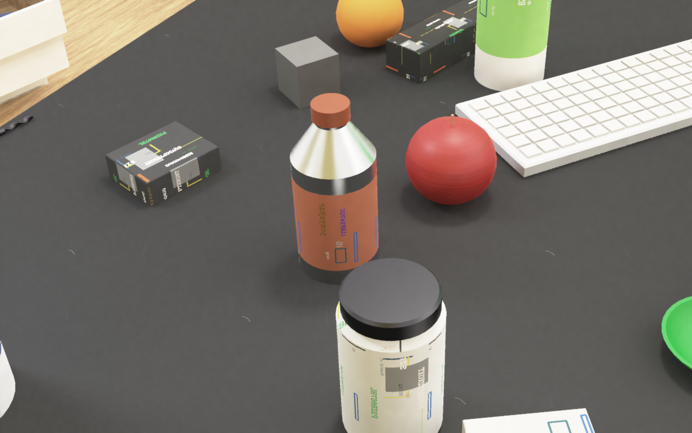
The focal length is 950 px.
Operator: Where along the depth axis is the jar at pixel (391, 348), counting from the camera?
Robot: ~576 mm
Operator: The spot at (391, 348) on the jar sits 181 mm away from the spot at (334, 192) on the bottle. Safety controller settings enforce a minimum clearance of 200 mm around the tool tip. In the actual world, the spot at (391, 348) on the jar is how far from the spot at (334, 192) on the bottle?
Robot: 181 mm
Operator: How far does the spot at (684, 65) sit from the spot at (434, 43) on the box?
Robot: ~267 mm
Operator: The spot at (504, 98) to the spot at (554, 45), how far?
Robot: ~162 mm
